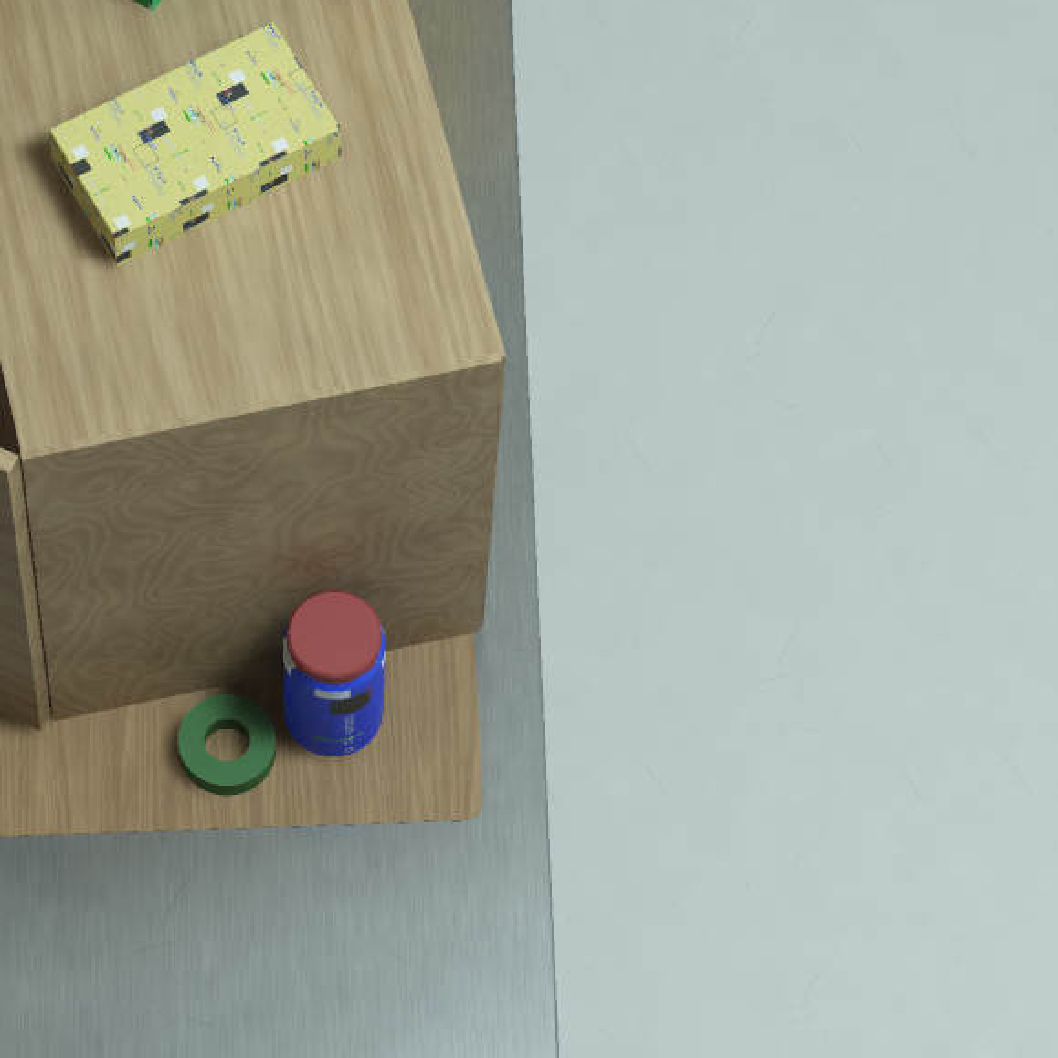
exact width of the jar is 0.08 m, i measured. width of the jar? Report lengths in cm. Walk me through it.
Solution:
True size = 8.0 cm (as stated)
Answer: 8.0 cm
